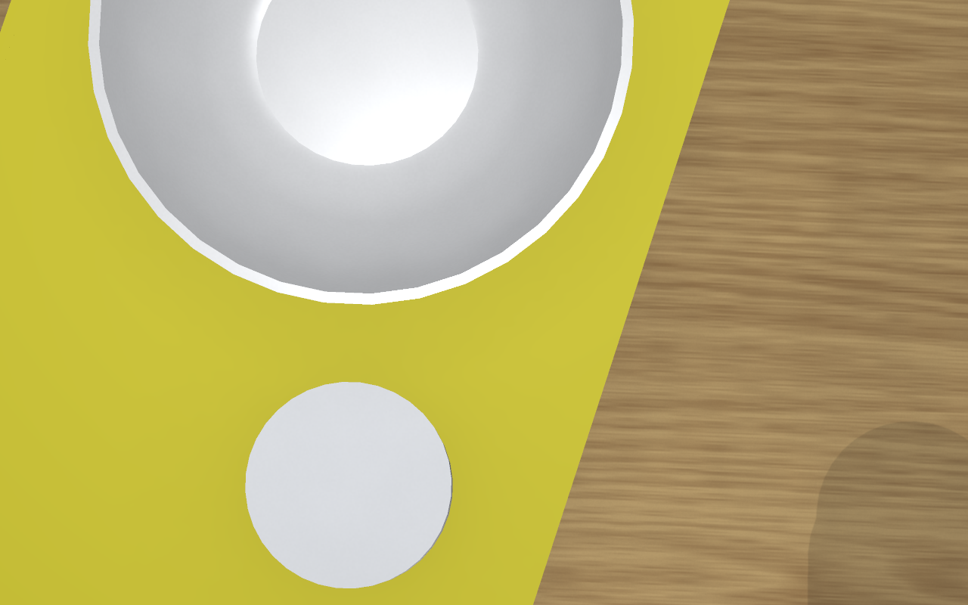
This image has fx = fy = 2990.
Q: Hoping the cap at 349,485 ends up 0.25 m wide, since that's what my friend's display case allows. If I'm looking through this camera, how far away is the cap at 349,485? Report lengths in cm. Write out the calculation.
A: Physical size ≈ 5.7 cm
Edges: (250, 517), (446, 452)
Size in pixels = sqrt((446 - 250)^2 + (517 - 452)^2) = 206 px
Distance from the camera = focal length * physical size / size in pixels = 2990 * 5.7 / 206 = 82.7 cm
